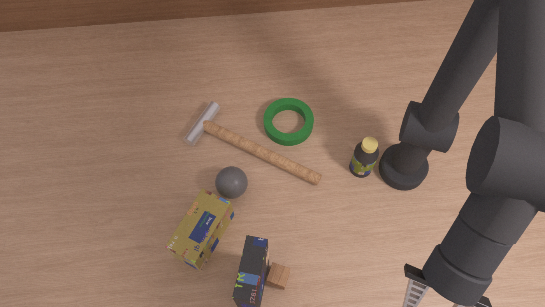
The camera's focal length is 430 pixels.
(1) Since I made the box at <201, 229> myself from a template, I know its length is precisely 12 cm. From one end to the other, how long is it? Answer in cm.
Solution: 12
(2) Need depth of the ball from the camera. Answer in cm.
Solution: 75.1
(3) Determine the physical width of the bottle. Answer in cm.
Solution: 4.1
